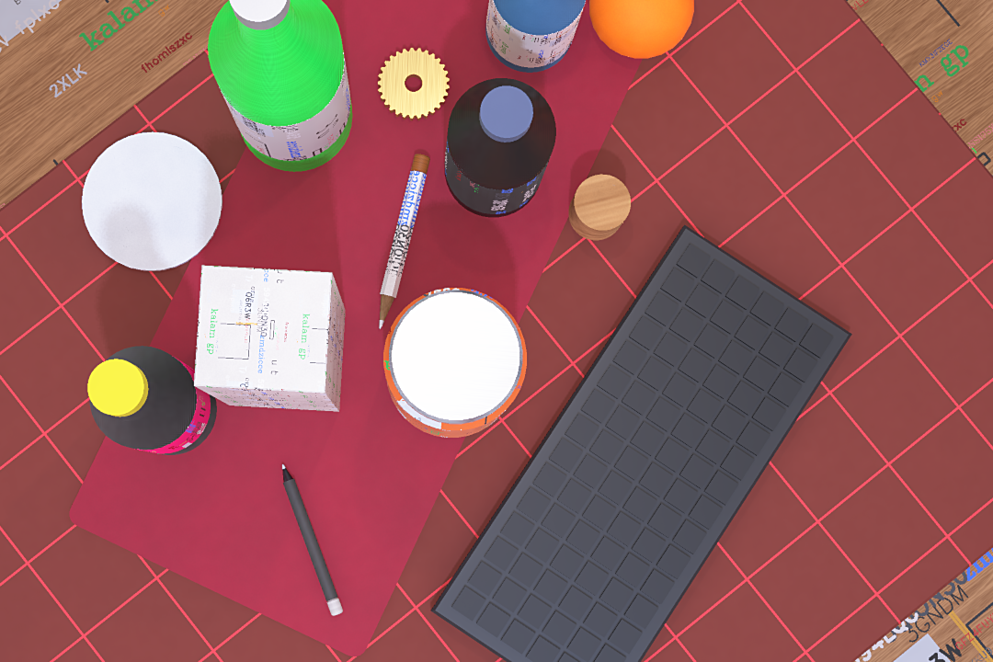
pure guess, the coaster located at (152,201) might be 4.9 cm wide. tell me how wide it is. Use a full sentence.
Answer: The coaster located at (152,201) measures 9.1 cm across.
